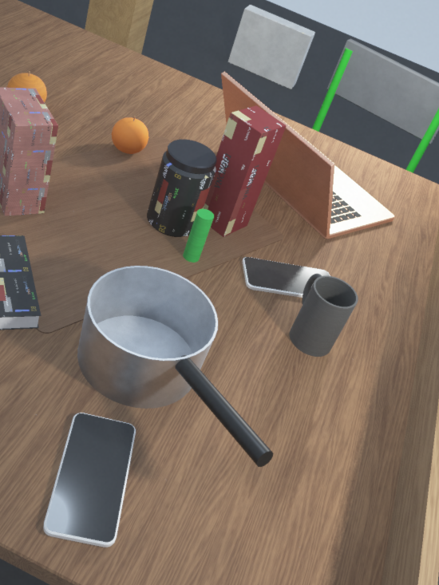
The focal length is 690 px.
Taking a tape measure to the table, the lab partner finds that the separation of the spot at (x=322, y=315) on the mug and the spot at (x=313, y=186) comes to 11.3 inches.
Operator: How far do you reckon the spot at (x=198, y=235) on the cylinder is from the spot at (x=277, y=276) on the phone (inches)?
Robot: Taking depth into account, the spot at (x=198, y=235) on the cylinder and the spot at (x=277, y=276) on the phone are 5.6 inches apart.
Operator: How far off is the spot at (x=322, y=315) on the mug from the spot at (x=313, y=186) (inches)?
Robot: The vector from the spot at (x=322, y=315) on the mug to the spot at (x=313, y=186) has a length of 11.3 inches.
